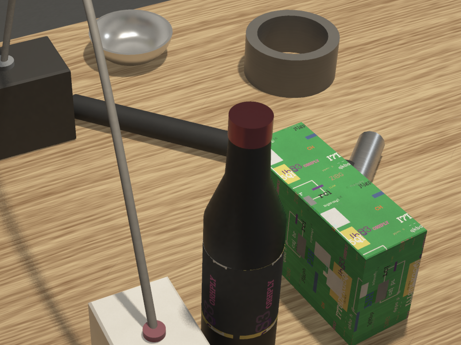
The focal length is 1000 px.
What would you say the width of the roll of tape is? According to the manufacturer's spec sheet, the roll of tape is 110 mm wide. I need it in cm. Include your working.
Real span = 11.0 cm (as stated)
No estimate is needed, so the answer is 11.0 cm.
